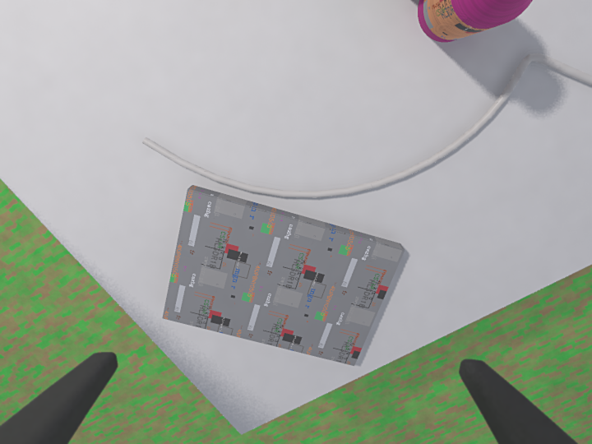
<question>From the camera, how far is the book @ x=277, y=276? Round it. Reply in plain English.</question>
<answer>Approximately 0.36 metres.</answer>
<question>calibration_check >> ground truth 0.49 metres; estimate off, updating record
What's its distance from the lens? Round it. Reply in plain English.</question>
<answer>The answer is 0.49 metres.</answer>
